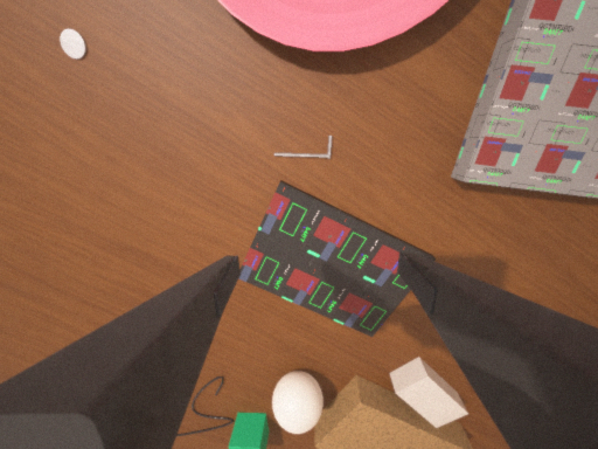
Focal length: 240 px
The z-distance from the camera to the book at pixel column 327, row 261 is 26.9 centimeters.
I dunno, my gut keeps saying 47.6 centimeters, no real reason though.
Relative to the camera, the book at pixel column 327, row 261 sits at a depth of 26.9 centimeters.
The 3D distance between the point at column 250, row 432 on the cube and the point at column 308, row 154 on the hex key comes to 40.9 centimeters.
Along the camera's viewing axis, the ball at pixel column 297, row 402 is 29.3 centimeters out.
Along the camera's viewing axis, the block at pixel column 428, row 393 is 30.8 centimeters out.
